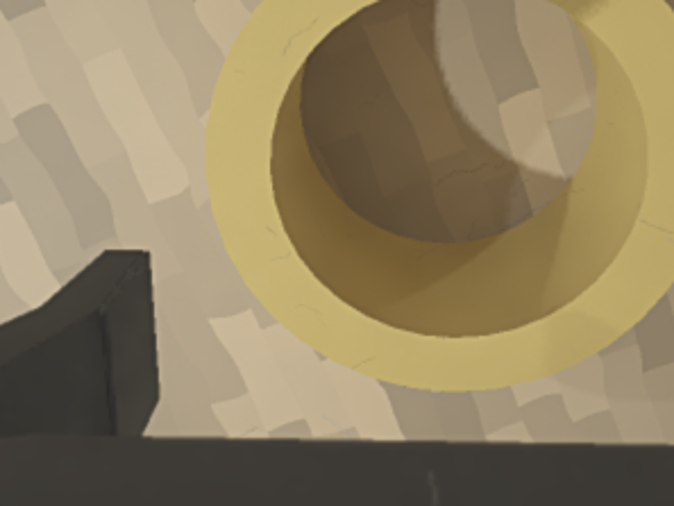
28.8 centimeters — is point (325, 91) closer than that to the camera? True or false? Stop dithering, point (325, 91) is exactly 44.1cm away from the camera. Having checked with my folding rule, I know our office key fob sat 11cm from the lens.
False.

